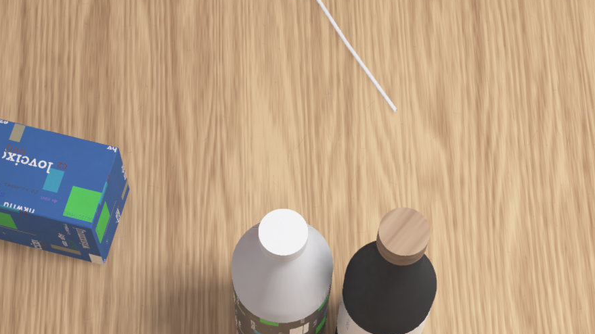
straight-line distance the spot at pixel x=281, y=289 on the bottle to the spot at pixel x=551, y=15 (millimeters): 400
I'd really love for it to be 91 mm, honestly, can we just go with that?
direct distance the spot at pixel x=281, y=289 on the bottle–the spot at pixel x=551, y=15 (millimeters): 400
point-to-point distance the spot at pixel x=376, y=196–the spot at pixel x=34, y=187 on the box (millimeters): 263
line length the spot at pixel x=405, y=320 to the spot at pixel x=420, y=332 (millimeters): 63
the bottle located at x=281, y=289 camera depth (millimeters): 806
